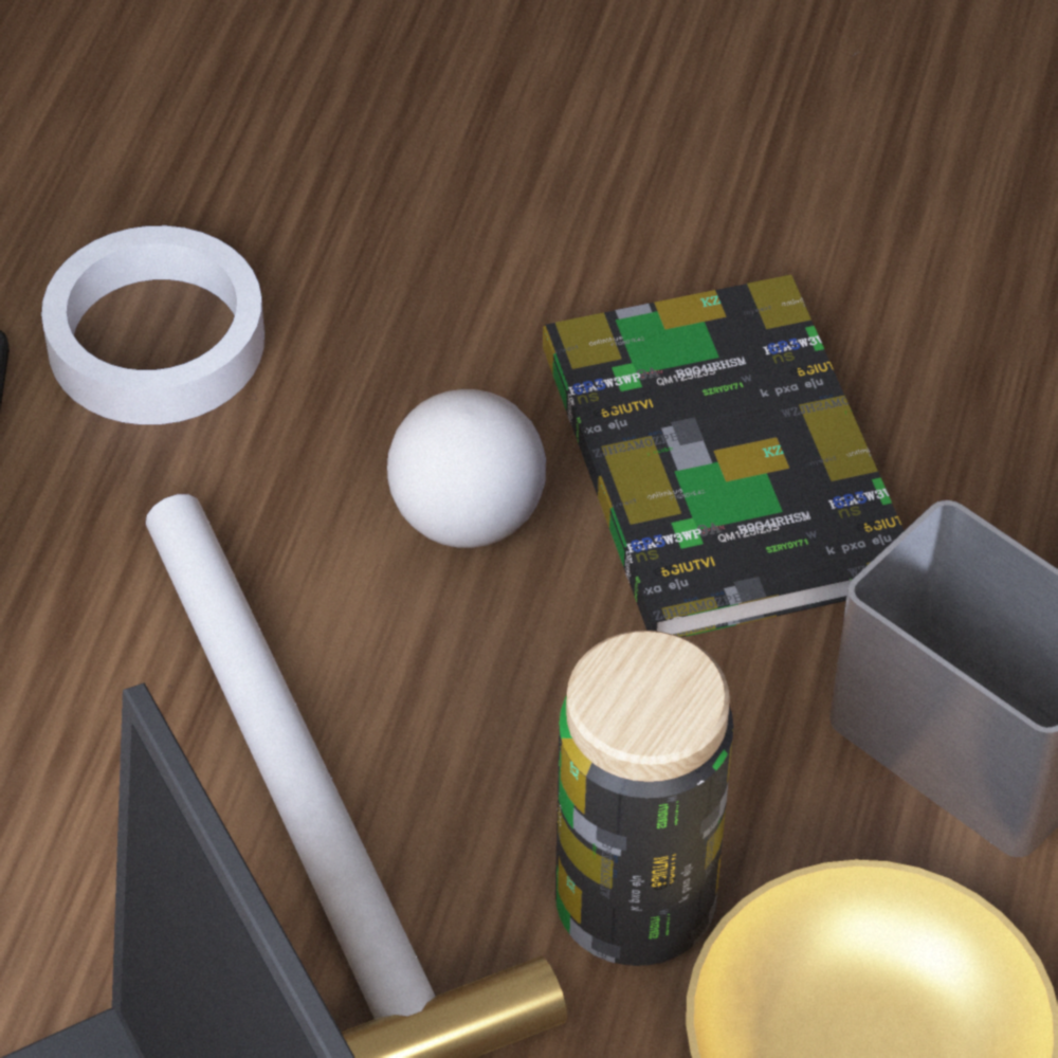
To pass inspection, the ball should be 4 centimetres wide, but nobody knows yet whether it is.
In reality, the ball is 7 centimetres wide.
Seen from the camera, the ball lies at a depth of 131 centimetres.
